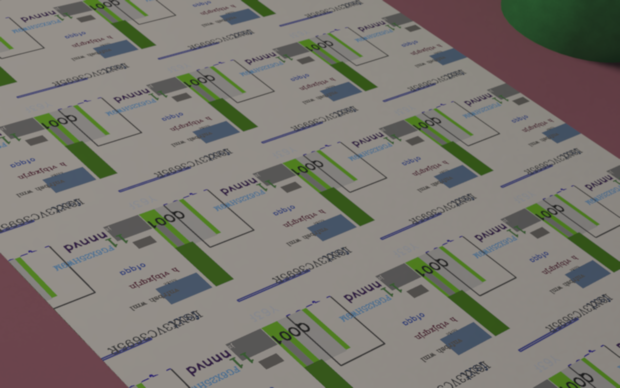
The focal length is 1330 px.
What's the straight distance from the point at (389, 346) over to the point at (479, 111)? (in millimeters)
Roughly 136 millimeters.
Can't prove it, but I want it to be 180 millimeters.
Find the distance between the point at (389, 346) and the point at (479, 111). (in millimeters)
136 millimeters or so.
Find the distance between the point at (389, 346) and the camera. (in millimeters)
Around 361 millimeters.
